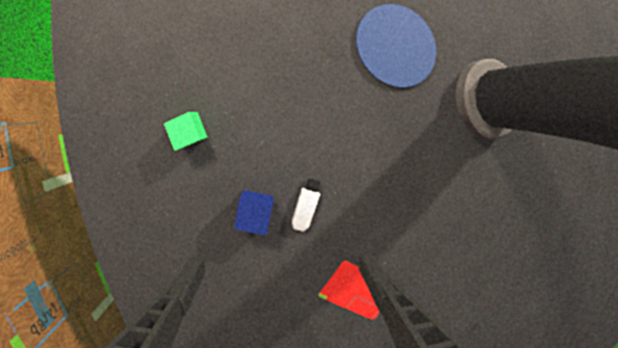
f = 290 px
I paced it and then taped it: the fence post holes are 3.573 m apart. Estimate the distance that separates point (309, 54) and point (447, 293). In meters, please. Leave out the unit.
0.338
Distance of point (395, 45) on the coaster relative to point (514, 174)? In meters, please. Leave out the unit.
0.225
